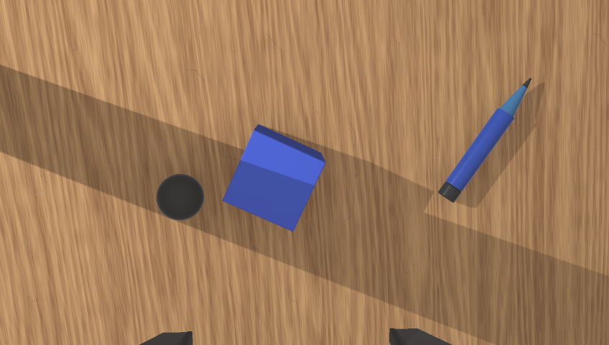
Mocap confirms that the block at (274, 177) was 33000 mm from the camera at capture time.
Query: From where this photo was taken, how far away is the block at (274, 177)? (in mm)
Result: About 390 mm, going by the photo. Is 33000 mm a typo?
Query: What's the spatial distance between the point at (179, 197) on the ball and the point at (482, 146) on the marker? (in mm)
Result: around 259 mm
